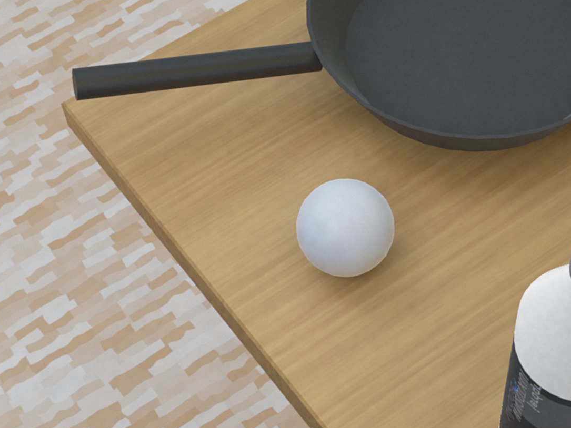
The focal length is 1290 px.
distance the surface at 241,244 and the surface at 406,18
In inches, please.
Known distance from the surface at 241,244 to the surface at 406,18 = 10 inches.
10 inches
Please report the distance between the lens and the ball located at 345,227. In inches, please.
34.6 inches
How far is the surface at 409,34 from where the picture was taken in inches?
41.6 inches
